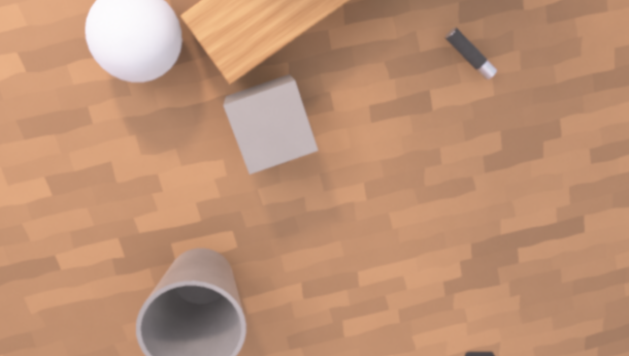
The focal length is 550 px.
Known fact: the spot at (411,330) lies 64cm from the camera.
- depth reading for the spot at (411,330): 64cm
